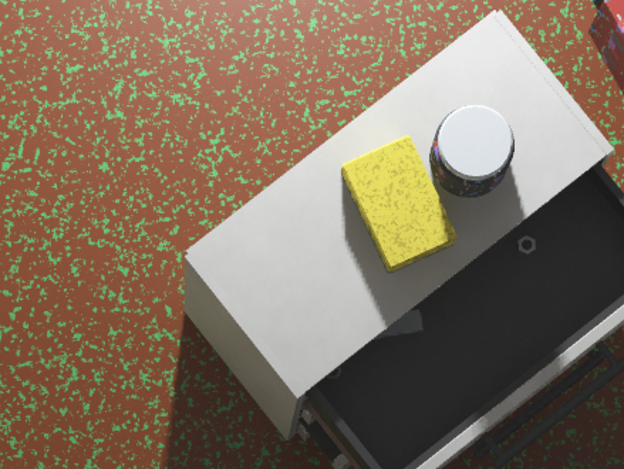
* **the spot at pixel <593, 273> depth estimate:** 4.37 m.
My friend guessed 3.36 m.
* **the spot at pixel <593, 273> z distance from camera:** 4.37 m.
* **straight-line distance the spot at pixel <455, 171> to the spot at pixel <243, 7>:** 0.61 m.
